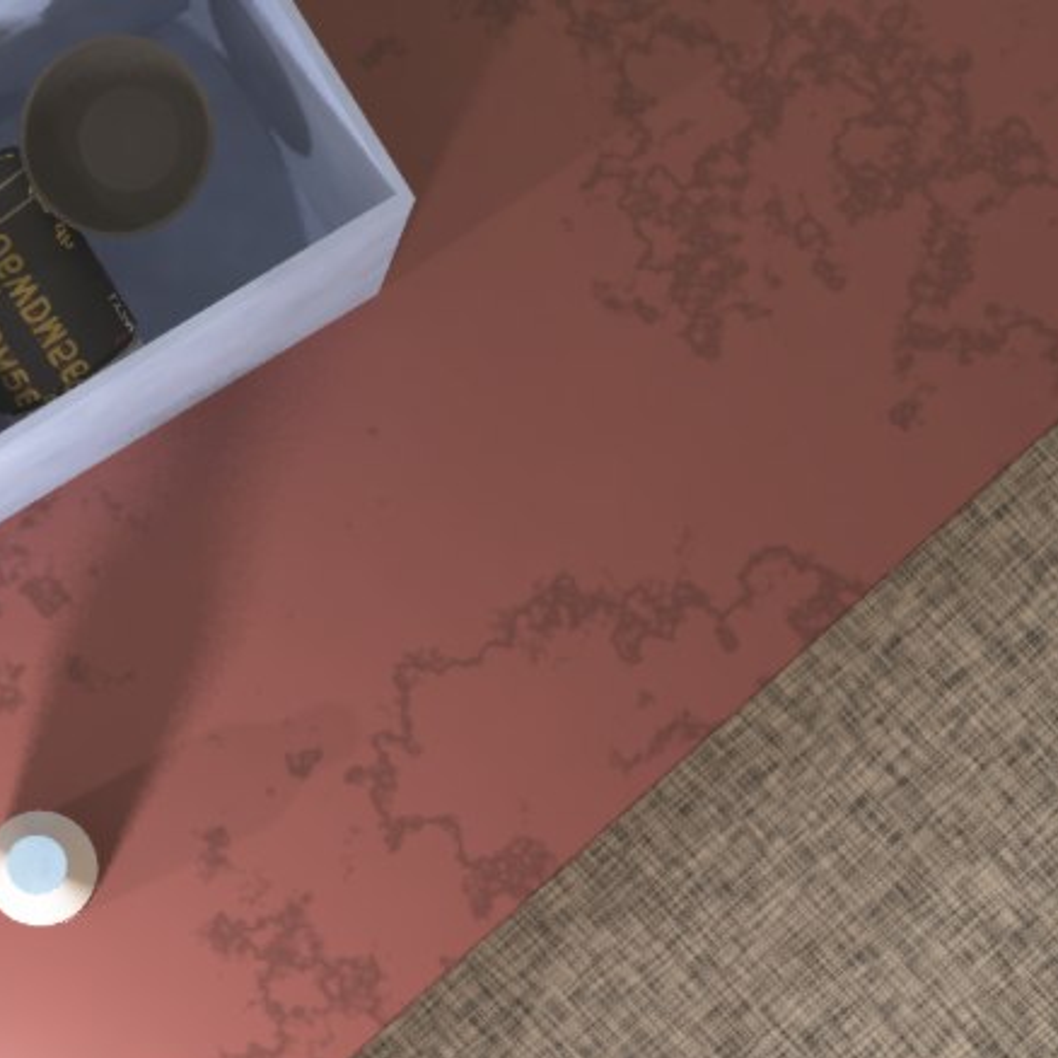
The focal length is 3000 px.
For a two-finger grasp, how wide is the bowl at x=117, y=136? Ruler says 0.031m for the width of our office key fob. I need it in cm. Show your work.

Depth ≈ 153.2 cm
Endpoints: (20, 136), (213, 136)
Span in the image = 213 - 20 = 193 px
True span = depth * span in the image / focal length = 153.2 * 193 / 3000 = 9.9 cm
